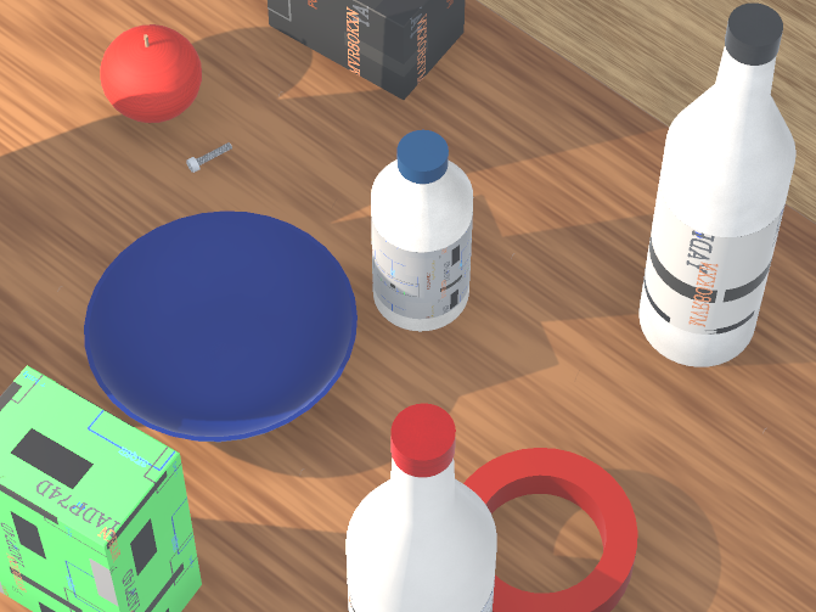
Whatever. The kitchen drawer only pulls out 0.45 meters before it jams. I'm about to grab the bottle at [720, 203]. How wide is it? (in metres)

about 0.07 meters

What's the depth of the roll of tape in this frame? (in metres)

about 1.35 meters

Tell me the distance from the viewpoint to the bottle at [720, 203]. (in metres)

about 1.29 meters

